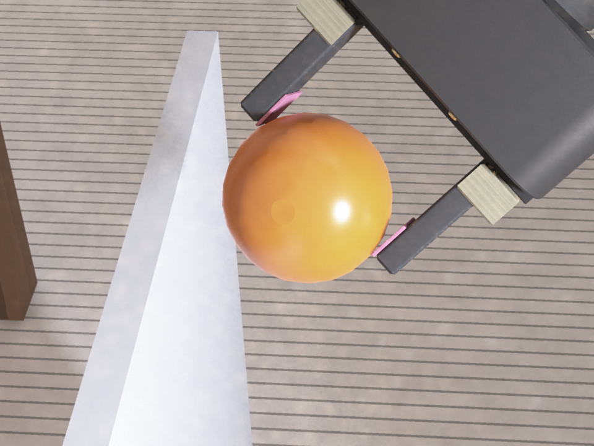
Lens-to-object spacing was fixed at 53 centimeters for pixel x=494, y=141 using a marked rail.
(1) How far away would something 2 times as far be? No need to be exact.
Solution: That comes to 106 centimeters.
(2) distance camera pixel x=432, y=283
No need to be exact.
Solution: The camera is 198 centimeters from pixel x=432, y=283.
